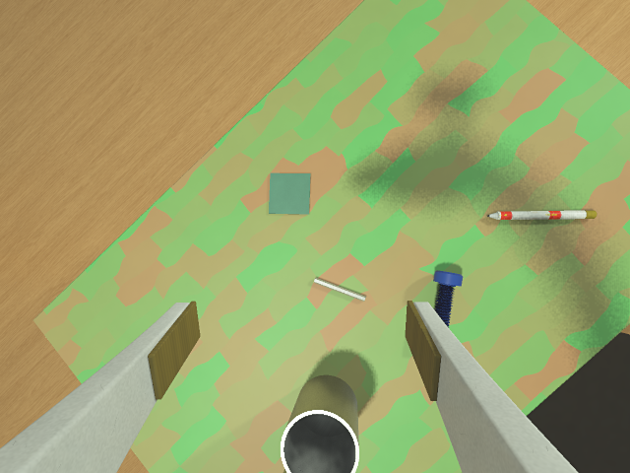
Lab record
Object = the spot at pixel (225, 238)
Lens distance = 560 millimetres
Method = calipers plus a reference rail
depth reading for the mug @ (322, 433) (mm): 519
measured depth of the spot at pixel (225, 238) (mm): 560
